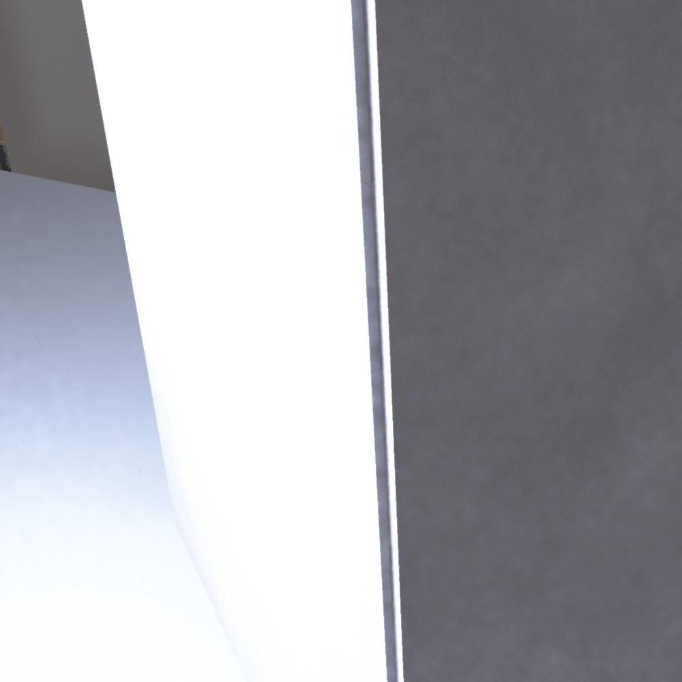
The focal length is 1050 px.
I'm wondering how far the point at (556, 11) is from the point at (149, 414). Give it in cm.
About 81 centimeters
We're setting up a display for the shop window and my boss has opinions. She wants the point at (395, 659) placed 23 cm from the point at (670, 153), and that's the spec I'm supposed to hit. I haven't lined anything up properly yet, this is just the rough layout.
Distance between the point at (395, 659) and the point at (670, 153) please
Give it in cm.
About 21.1 centimeters
